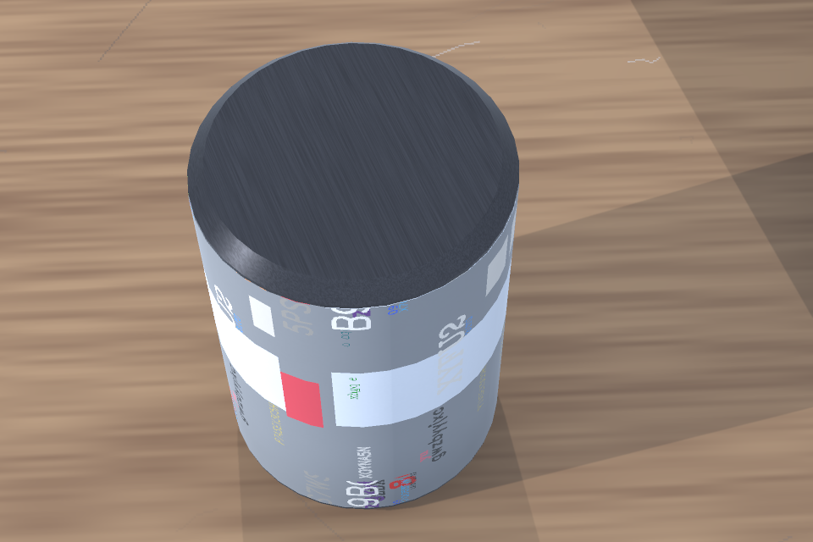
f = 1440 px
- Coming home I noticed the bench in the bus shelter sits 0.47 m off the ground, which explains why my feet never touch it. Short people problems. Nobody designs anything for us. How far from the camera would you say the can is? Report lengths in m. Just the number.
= 0.302
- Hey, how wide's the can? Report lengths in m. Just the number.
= 0.071
